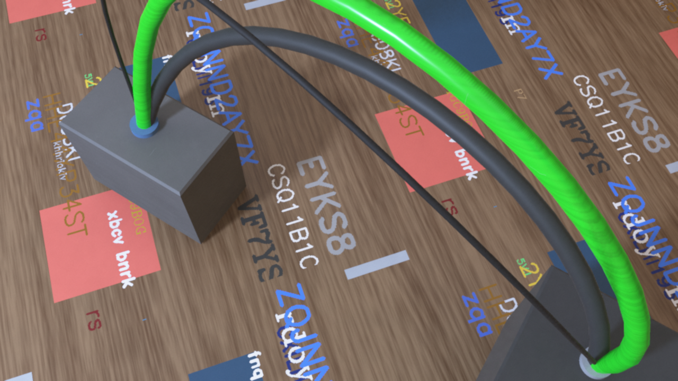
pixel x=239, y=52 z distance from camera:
70.6 cm.
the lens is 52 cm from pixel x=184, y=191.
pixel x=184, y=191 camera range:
52 cm.
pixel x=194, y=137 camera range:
54.1 cm.
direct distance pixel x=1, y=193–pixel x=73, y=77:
14.3 cm.
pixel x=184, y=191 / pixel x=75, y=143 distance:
12.1 cm.
